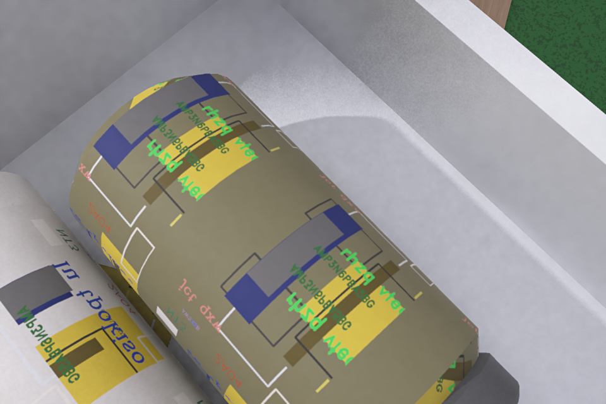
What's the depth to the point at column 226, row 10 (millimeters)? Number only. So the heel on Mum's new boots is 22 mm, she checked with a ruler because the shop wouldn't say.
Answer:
271
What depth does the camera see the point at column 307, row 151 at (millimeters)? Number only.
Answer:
250
